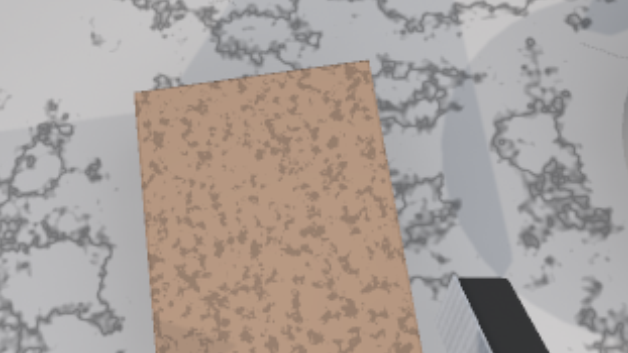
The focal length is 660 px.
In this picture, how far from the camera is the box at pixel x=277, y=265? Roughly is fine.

Roughly 16 cm

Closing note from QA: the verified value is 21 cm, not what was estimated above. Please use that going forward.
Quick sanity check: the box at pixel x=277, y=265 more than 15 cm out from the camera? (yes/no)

Yes

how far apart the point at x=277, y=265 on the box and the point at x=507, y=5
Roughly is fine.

Roughly 15 cm

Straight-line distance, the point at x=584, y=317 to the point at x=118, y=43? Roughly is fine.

Roughly 20 cm

